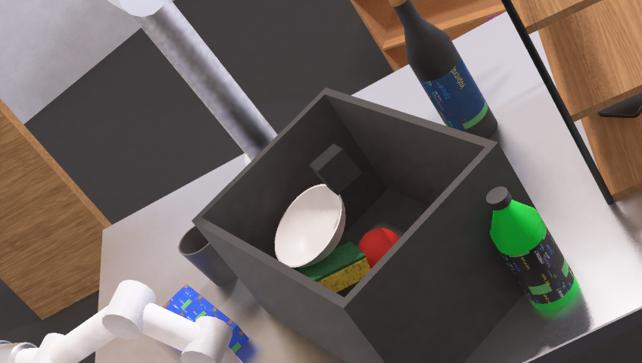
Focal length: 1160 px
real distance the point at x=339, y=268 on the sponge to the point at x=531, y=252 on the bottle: 0.32 m
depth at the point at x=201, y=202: 2.2 m
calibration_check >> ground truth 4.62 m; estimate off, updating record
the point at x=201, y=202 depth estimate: 4.62 m
